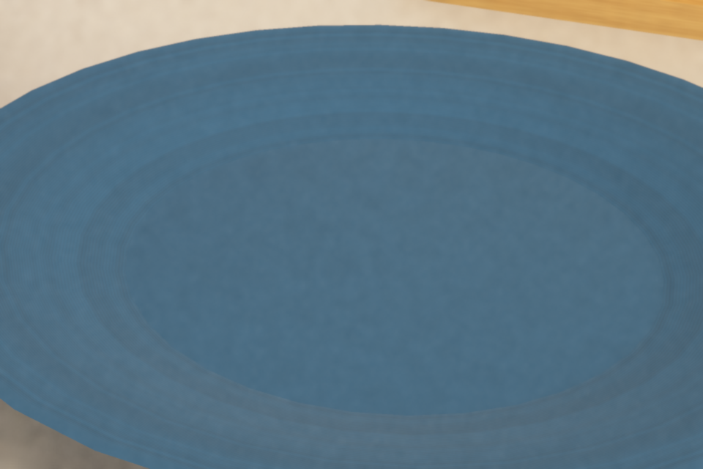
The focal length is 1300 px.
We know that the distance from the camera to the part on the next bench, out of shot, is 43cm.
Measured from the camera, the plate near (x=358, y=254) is 34cm away.
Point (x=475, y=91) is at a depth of 41cm.
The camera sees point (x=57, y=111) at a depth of 37cm.
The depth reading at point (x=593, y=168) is 38cm.
